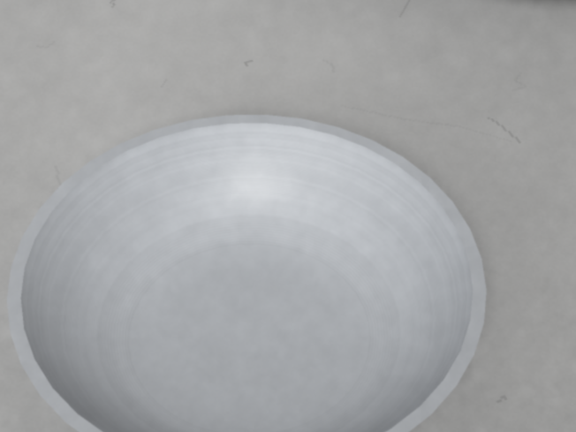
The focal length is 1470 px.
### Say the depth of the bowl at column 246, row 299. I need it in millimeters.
348 millimetres.

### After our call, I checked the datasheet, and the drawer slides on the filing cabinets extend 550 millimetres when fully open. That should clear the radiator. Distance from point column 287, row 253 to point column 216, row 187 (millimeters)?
24 millimetres.

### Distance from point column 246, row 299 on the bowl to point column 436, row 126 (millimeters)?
80 millimetres.

